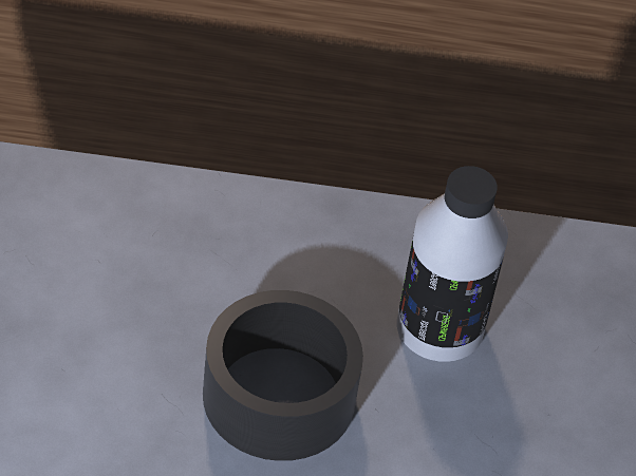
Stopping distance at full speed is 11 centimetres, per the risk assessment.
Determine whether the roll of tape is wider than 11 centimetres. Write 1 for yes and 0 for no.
0

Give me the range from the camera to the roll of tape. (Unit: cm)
approx. 136 centimetres

